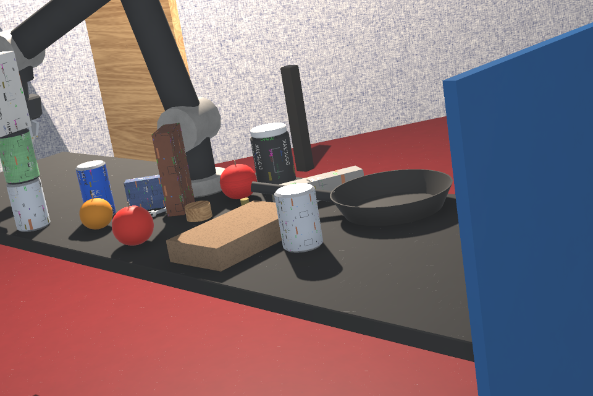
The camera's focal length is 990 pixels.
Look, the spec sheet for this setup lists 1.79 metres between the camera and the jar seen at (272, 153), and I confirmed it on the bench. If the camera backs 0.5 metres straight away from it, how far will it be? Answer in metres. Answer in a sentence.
That comes to 2.29 metres.
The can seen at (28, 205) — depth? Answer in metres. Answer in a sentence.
The depth is 1.78 metres.
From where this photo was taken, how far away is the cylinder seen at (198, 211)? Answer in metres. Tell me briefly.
1.69 metres.
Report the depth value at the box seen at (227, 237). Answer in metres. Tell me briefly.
1.47 metres from the camera.
